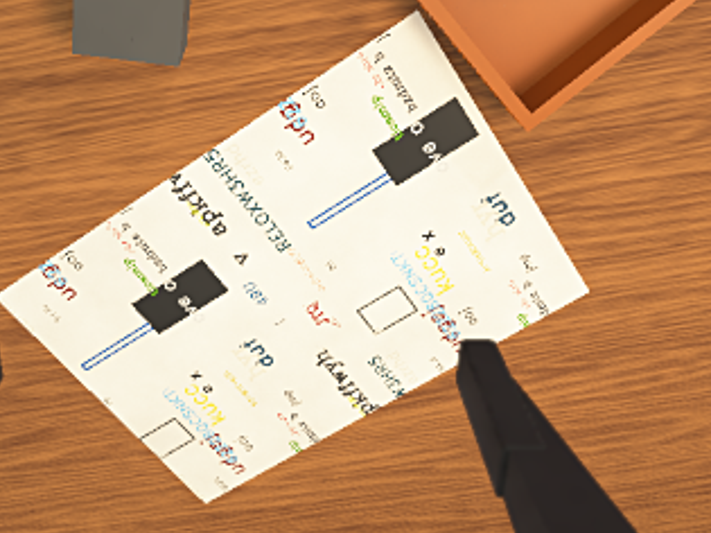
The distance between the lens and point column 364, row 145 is 41.7 centimeters.
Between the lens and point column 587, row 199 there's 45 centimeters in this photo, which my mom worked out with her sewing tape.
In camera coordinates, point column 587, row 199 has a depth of 45 centimeters.
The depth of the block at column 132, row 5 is 32.2 centimeters.
